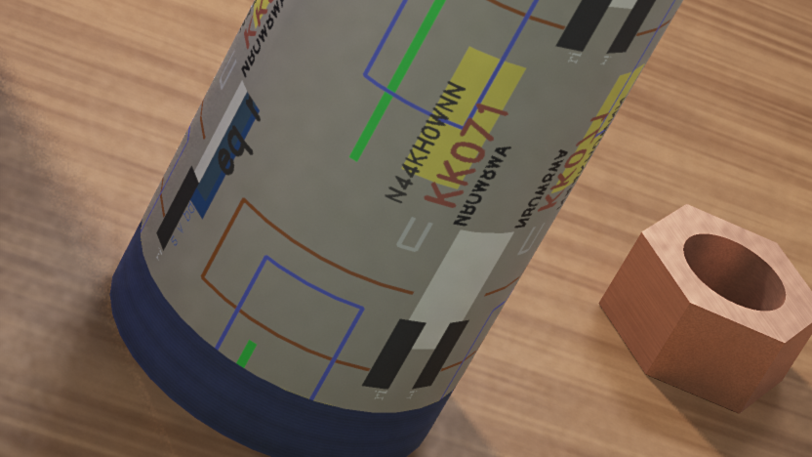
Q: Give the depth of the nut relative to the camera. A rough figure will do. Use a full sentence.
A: The camera sees the nut at a depth of 70 cm.
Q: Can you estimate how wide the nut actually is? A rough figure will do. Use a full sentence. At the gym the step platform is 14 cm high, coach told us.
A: The physical width of the nut comes out to 4 cm.
